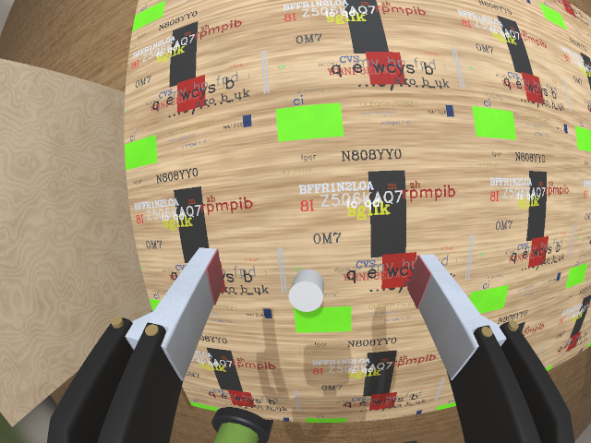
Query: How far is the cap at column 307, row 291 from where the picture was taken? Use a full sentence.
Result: Along the camera's viewing axis, the cap at column 307, row 291 is 20 centimetres out.
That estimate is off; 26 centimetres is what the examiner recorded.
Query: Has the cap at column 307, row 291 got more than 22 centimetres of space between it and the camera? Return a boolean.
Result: True
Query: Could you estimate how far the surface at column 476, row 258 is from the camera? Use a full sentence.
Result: The surface at column 476, row 258 sits 26 centimetres from the camera.
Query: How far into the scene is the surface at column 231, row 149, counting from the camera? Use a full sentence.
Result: The surface at column 231, row 149 is at a depth of 28 centimetres.
